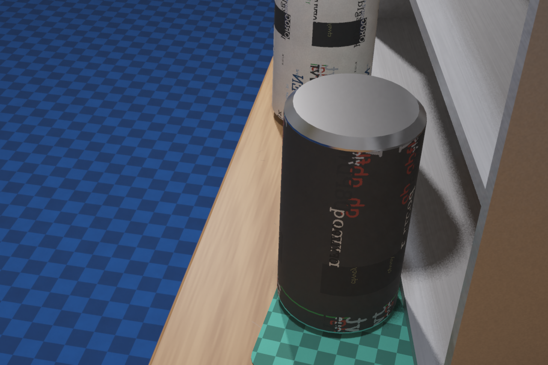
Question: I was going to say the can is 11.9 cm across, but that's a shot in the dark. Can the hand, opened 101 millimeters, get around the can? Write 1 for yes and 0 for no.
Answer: 1

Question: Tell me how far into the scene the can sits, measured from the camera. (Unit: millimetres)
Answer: 343

